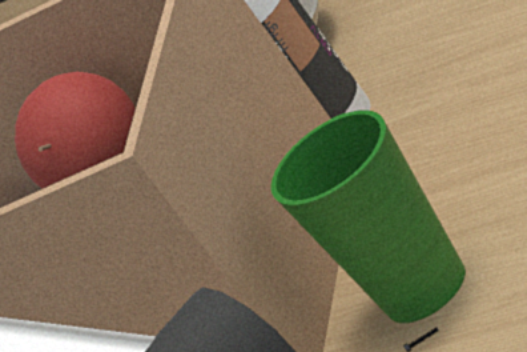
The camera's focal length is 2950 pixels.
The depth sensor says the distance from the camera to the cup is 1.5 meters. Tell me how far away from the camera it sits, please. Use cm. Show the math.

Depth ≈ 150.0 cm (from the question)
Answer: 150.0 cm
